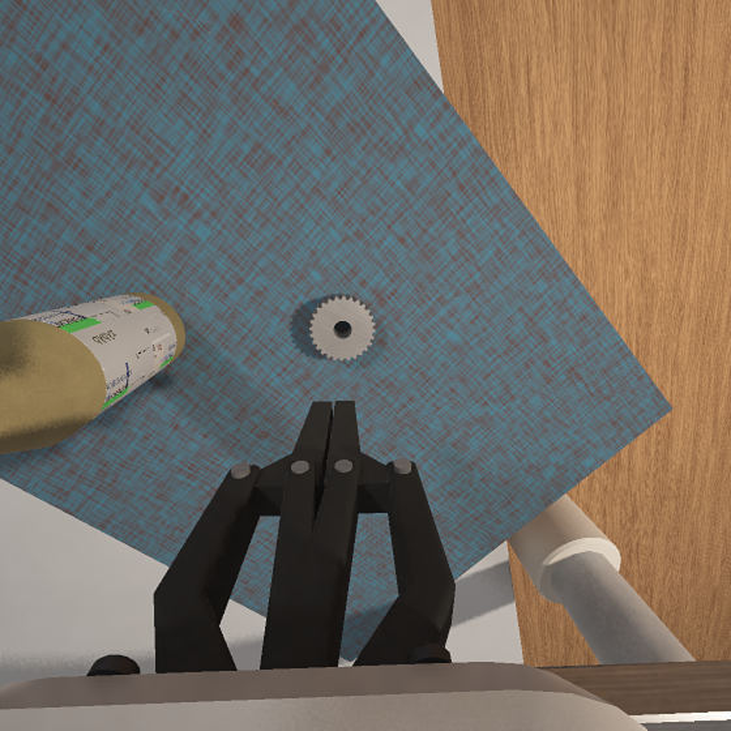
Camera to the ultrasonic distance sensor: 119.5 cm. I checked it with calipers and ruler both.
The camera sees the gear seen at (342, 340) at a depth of 23.9 cm.
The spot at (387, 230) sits 23.5 cm from the camera.
